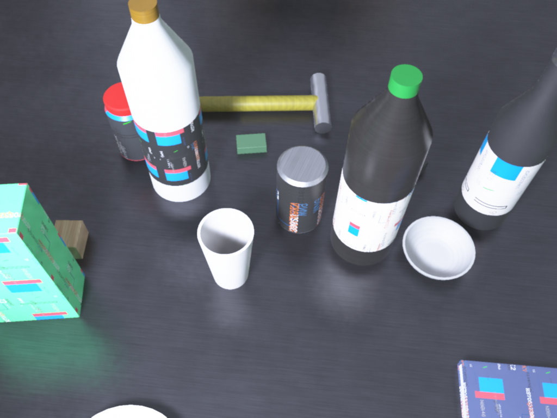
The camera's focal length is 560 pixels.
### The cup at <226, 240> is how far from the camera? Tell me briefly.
Depth: 730mm.

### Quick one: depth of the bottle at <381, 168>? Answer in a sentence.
It's about 584mm away.

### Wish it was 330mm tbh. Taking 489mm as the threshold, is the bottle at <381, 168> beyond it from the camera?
yes

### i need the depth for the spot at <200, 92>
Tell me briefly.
941mm or so.

